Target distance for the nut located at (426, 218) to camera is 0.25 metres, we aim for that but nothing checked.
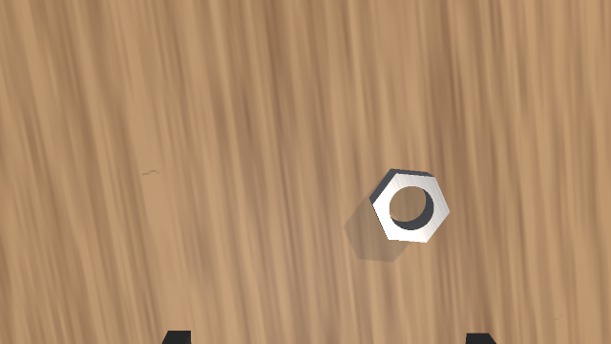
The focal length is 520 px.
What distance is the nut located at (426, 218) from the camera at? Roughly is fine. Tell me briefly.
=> Its depth is about 0.15 metres.
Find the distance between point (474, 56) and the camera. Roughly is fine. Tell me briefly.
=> 0.15 metres, roughly.
